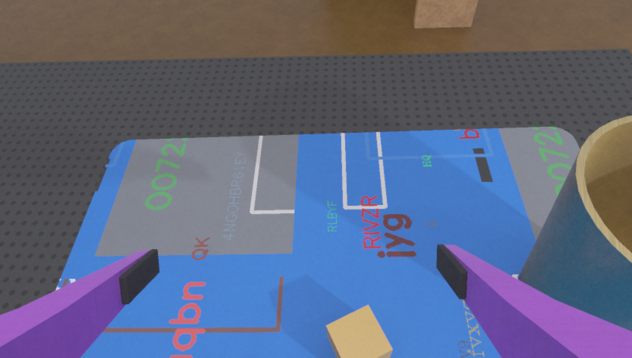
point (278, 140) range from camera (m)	0.322
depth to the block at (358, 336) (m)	0.207
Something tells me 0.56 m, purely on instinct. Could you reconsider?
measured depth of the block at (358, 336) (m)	0.207
